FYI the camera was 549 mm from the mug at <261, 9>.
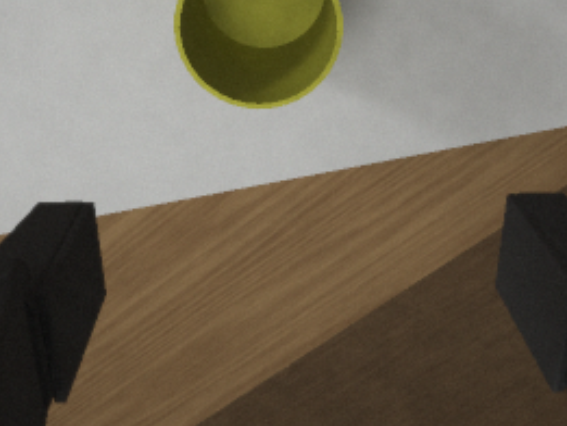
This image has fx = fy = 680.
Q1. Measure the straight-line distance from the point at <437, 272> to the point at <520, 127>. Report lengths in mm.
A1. 1266 mm

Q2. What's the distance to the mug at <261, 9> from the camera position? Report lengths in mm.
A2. The camera is 549 mm from the mug at <261, 9>.

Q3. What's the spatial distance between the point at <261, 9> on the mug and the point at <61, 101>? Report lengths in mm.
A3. Straight line: 198 mm.

